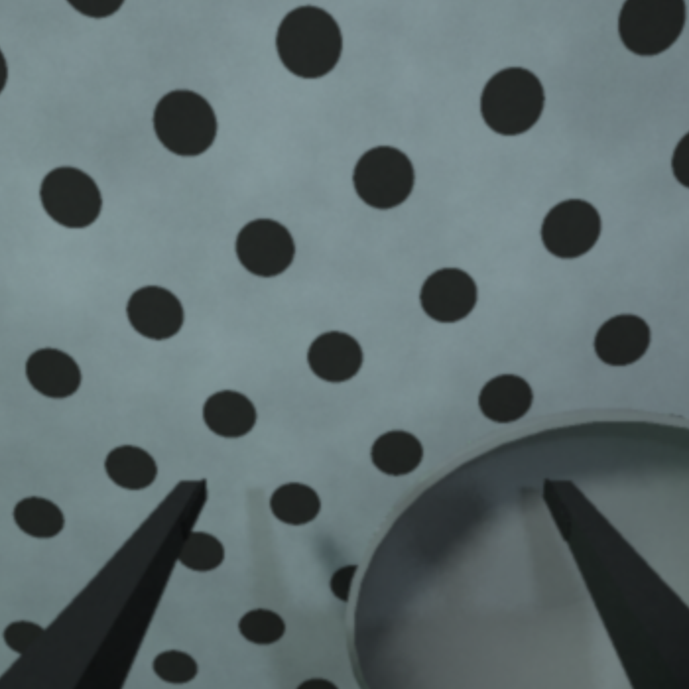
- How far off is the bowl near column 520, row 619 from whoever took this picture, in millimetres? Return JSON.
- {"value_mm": 245}
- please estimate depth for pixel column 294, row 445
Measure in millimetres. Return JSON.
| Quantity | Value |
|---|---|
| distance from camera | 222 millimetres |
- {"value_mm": 222}
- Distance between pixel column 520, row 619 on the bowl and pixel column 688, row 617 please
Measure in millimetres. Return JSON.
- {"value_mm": 152}
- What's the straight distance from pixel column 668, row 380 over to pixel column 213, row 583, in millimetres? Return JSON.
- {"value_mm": 208}
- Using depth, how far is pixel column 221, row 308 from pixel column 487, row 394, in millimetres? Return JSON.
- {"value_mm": 106}
